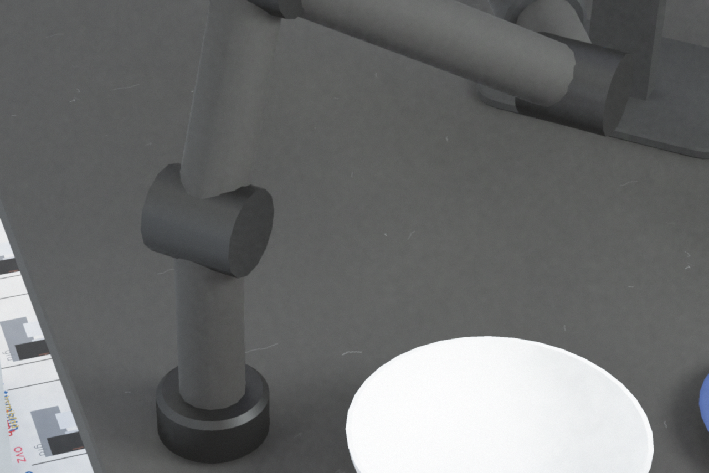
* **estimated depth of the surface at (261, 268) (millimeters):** 1333
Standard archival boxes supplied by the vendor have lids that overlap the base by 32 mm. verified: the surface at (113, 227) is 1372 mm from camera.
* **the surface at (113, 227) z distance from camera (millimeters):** 1372
